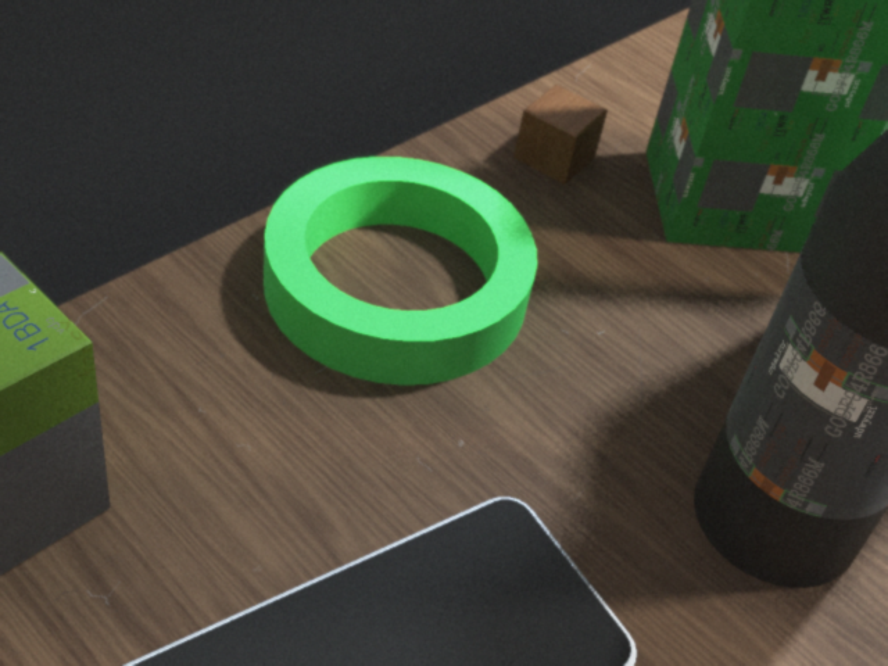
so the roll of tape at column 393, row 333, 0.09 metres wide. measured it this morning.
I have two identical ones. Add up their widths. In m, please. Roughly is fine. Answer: 0.18
